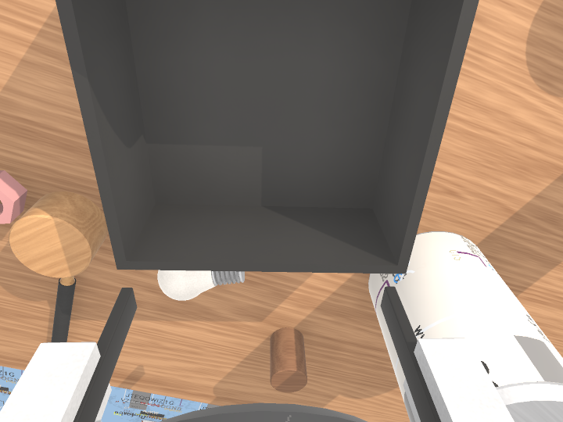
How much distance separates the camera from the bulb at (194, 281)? 22 cm
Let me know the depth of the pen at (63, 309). 25 cm
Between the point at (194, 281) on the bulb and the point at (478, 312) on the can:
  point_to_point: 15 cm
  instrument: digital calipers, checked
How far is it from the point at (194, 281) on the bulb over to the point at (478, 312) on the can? 15 cm
